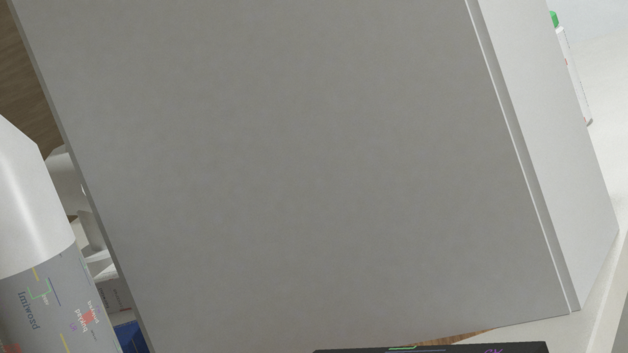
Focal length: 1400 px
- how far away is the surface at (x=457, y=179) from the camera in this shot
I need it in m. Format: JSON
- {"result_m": 0.989}
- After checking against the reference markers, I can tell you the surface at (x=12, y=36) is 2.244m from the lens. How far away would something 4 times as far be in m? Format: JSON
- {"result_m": 8.976}
